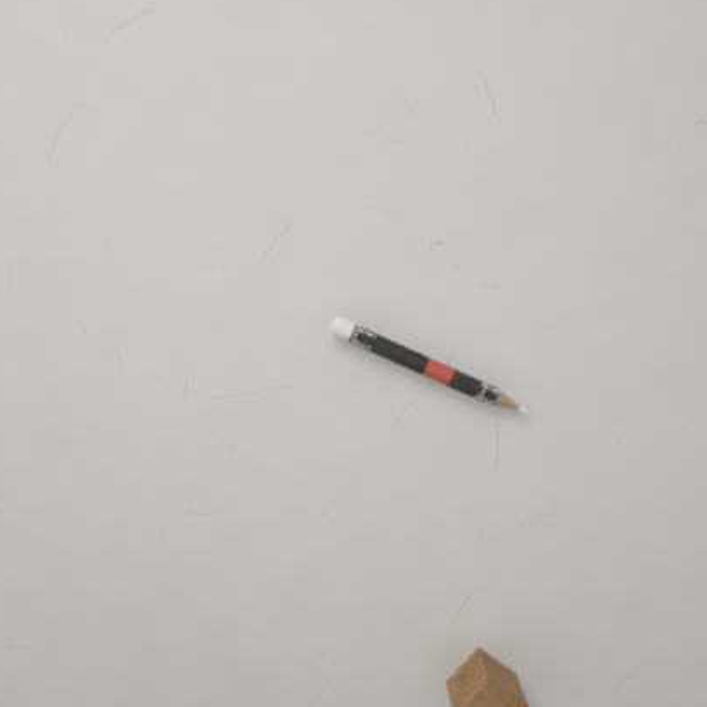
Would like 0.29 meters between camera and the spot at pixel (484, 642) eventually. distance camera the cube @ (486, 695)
Approx. 0.362 meters.
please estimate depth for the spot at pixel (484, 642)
Approx. 0.382 meters.
